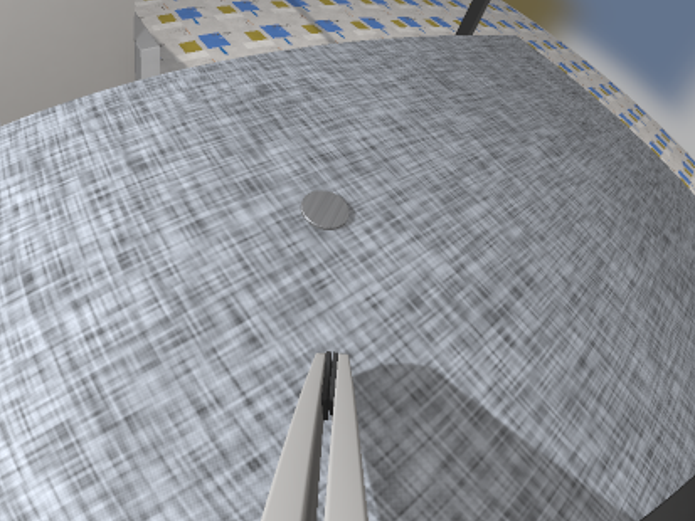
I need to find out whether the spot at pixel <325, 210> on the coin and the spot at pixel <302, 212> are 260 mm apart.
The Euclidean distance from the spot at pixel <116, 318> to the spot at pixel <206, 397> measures 44 mm.
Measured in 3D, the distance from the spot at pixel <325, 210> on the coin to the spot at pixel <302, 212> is 11 mm.
